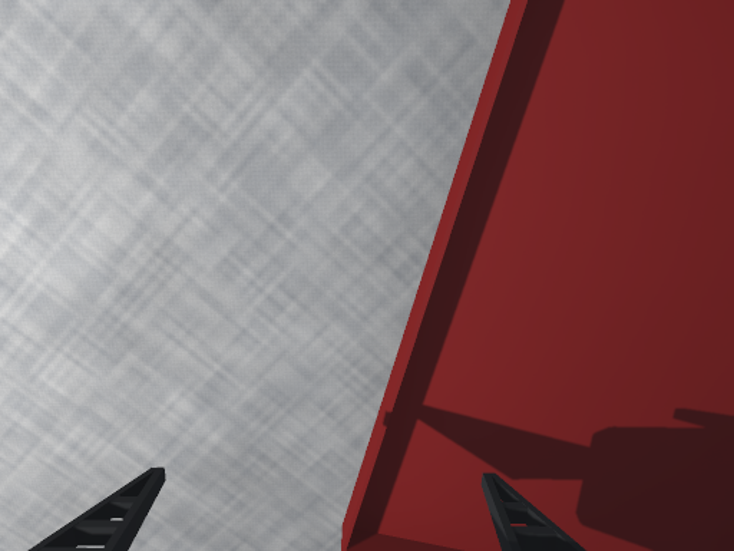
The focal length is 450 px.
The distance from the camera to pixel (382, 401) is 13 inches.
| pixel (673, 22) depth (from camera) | 10 inches |
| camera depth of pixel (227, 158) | 11 inches |
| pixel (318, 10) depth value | 10 inches |
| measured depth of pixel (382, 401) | 13 inches |
